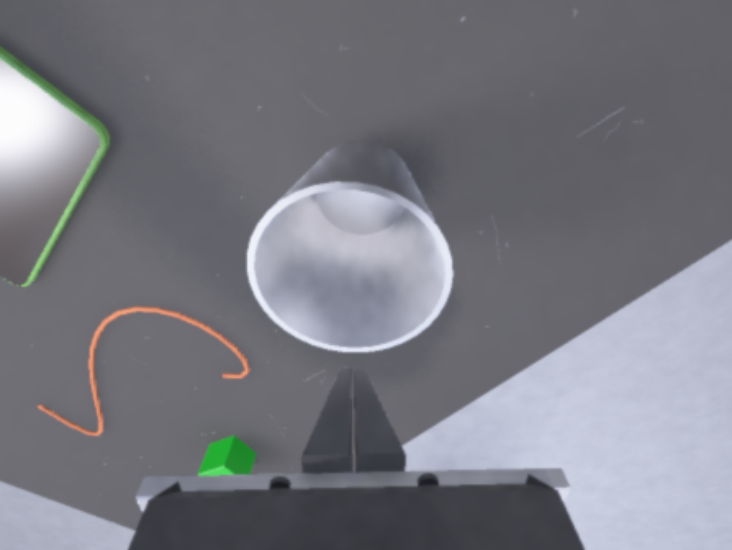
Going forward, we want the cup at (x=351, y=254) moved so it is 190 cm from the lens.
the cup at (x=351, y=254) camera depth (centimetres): 25.3
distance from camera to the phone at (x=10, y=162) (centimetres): 24.8
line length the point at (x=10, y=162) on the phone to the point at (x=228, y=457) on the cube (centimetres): 28.7
